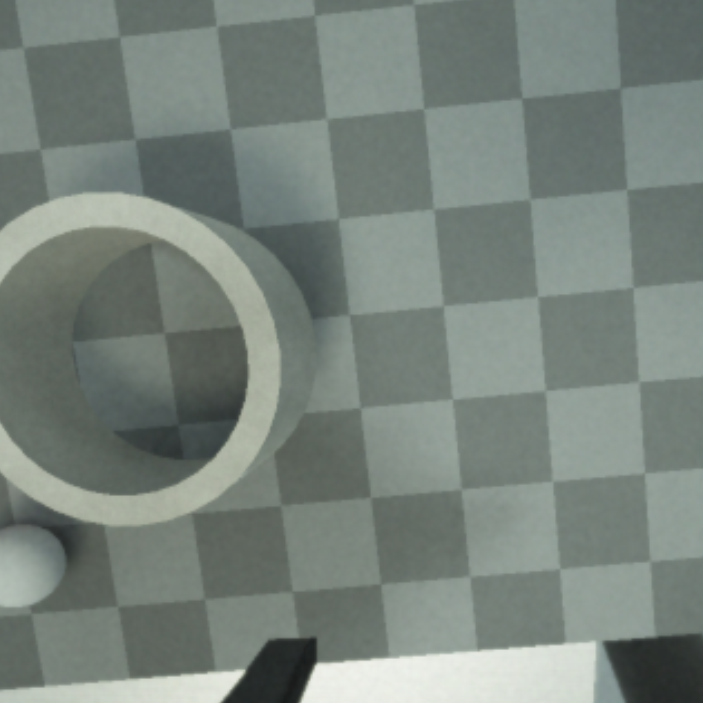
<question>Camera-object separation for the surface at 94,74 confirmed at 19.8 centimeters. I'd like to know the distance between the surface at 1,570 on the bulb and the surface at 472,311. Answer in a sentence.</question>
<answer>I get 13.1 centimeters.</answer>
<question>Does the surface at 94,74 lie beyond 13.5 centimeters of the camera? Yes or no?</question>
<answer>yes</answer>
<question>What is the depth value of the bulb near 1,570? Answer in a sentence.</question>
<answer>It's 18.9 centimeters away.</answer>
